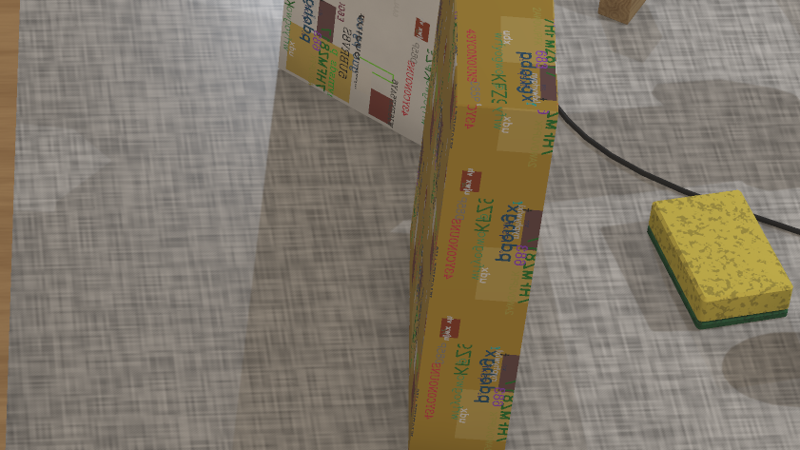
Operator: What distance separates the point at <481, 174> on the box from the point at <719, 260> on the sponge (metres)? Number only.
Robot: 0.32
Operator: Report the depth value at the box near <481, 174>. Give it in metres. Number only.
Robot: 1.98
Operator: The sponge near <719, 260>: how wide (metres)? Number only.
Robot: 0.07
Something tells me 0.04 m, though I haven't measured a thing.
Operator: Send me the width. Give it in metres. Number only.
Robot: 0.07
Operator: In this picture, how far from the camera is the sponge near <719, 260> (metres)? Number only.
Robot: 2.26
